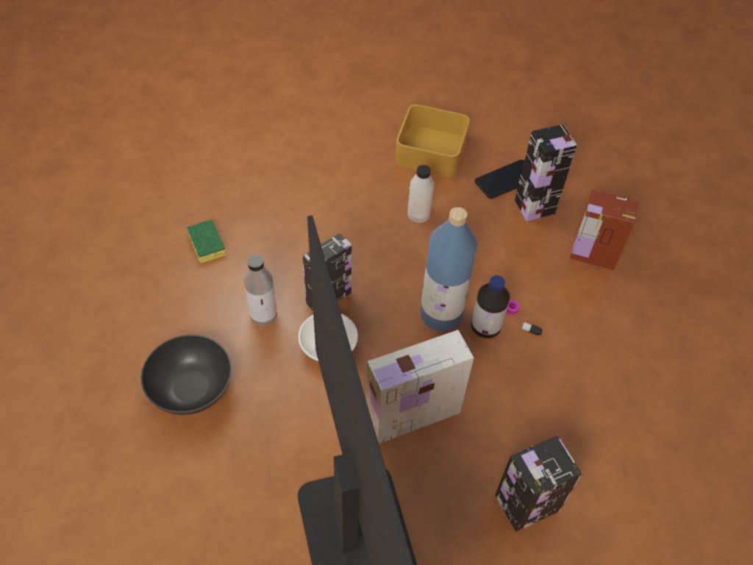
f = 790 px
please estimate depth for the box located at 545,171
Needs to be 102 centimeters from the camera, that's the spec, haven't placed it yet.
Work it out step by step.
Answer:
Physical size ≈ 9.5 cm
Opposite edges: (523, 167), (566, 178)
Apparent size = √((566 − 523)² + (178 − 167)²) = 44 px
Distance from the camera = focal length × physical size ÷ apparent size = 790 × 9.5 ÷ 44 = 170.6 cm
